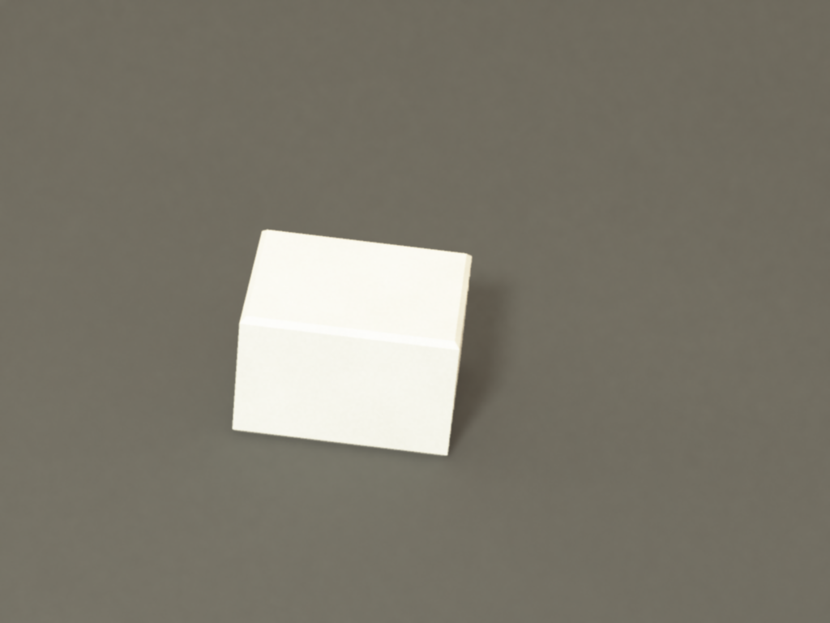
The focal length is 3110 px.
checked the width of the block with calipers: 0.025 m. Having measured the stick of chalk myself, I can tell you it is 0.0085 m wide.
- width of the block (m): 0.025
